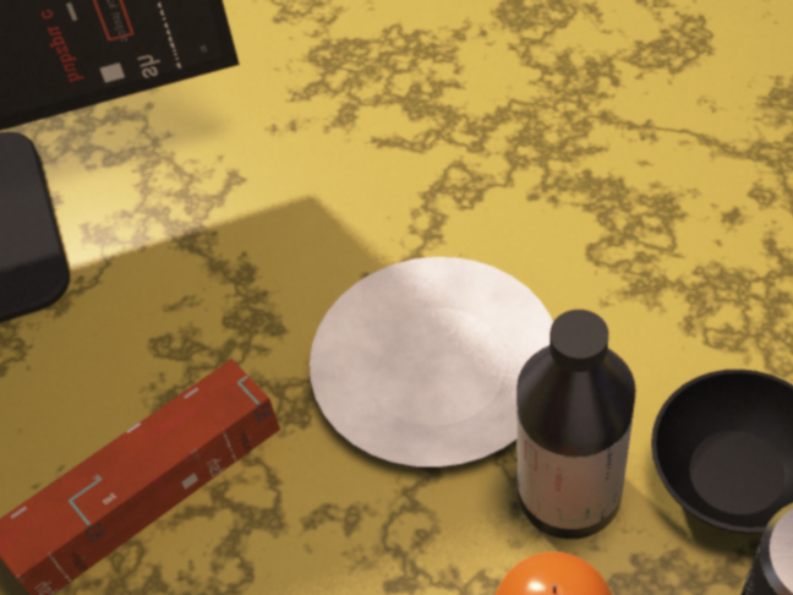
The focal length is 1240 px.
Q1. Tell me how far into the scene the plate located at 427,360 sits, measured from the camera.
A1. The plate located at 427,360 sits 32.3 inches from the camera.

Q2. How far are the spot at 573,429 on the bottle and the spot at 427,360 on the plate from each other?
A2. The direct distance between the spot at 573,429 on the bottle and the spot at 427,360 on the plate works out to 7.8 inches.

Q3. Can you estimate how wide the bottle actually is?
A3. The width of the bottle is 2.4 inches.

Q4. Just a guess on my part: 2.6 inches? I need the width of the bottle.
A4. The span of the bottle from edge to edge is 2.4 inches.

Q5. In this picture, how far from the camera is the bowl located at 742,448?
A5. The distance from the camera to the bowl located at 742,448 is 31 inches.

